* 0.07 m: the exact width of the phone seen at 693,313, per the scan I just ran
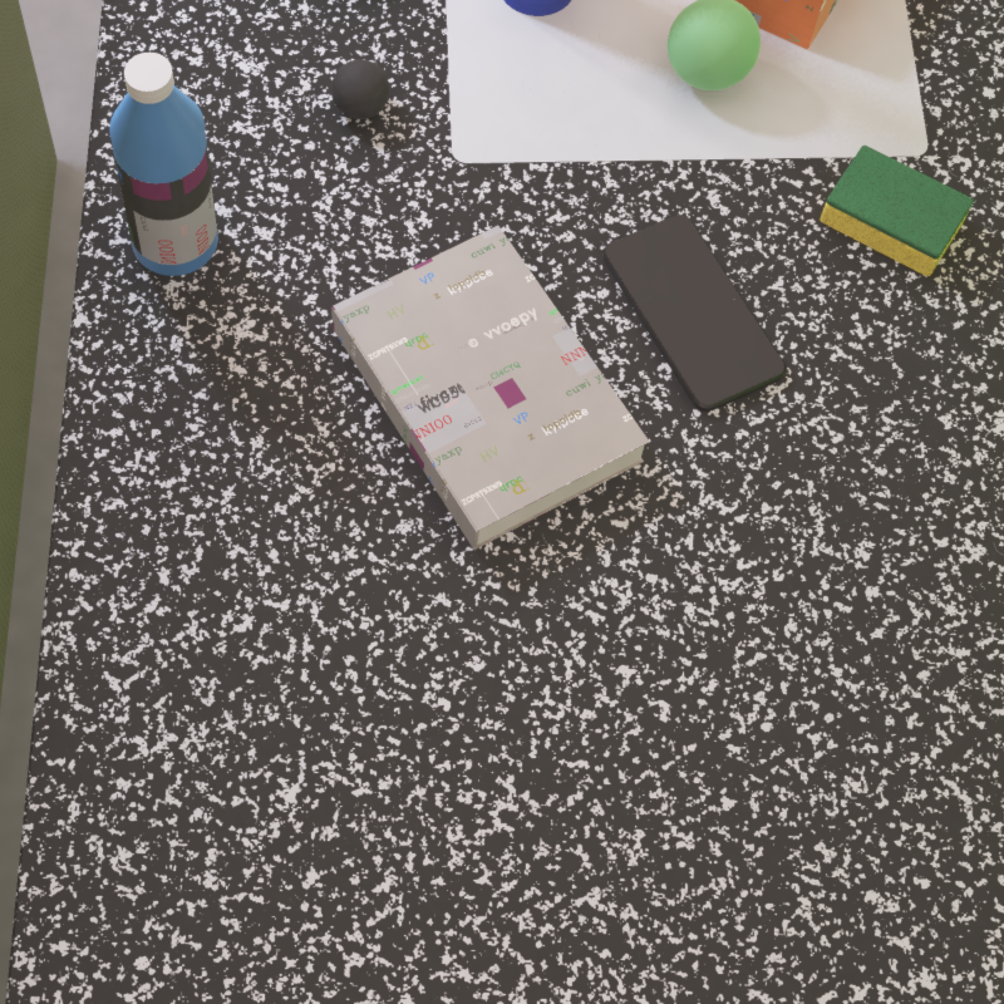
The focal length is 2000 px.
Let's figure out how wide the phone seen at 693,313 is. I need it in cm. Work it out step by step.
Actual size: about 7.0 cm, as given
Answer: 7.0 cm
